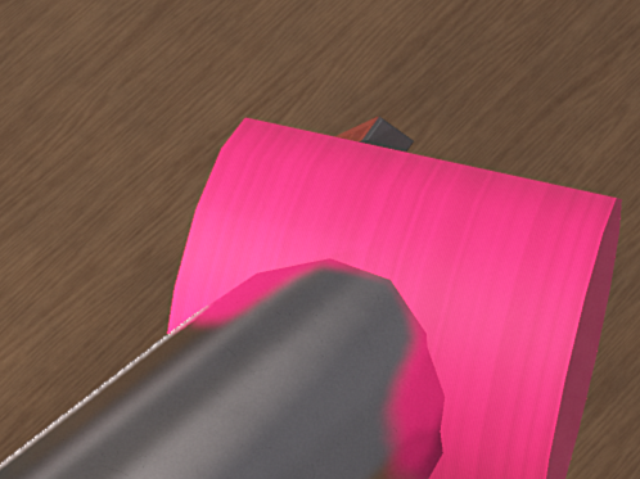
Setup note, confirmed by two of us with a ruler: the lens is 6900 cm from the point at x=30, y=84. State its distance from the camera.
About 243.7 cm, going by the photo. Is 6900 cm a typo?
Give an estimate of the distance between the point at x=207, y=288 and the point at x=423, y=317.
Approximately 6.4 cm.
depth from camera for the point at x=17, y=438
The depth is 217.2 cm.
